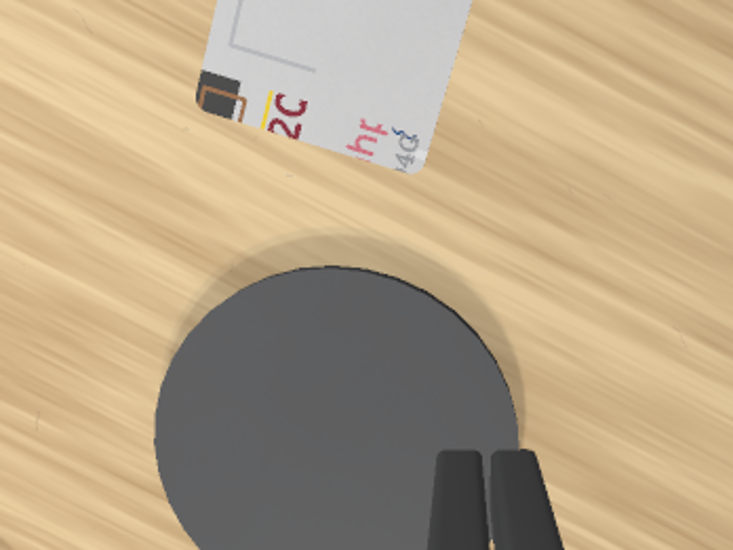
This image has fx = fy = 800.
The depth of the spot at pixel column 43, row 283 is 19.9 cm.
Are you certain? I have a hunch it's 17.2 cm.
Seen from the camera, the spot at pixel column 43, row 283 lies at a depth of 19.9 cm.
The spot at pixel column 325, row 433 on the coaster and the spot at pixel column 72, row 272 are 7.2 cm apart.
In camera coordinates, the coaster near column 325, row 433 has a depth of 19.3 cm.
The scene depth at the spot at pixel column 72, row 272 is 19.8 cm.
